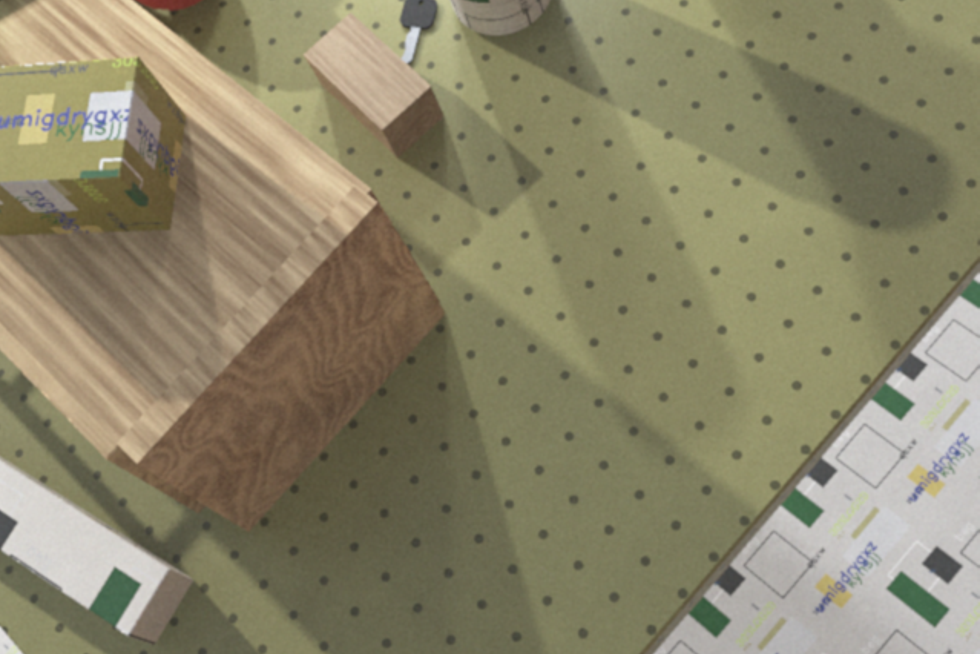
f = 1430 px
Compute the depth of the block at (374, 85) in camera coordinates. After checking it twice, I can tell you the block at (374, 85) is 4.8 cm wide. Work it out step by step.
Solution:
Physical span = 4.8 cm (from the question)
Edges: (348, 110), (400, 58)
Apparent span = sqrt((400 - 348)^2 + (110 - 58)^2) = 74 px
Depth = focal length * physical span / apparent span = 1430 * 4.8 / 74 = 92.8 cm
